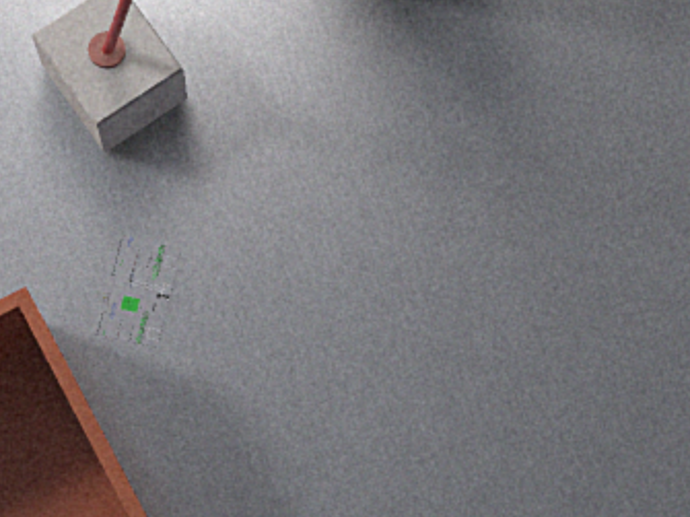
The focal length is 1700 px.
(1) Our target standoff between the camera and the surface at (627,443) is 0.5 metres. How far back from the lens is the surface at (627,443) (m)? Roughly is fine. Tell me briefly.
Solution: 1.4 metres.
